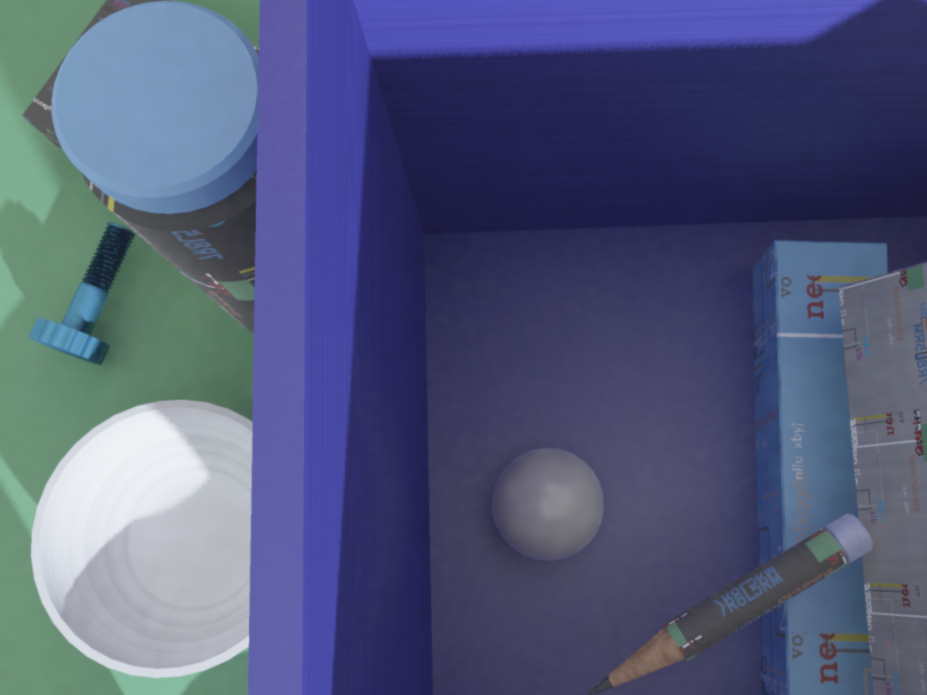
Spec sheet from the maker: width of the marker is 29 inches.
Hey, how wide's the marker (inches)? About 0.5 inches, going by the photo. Is 29 inches a typo?
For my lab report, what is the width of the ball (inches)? It's about 1.6 inches across.
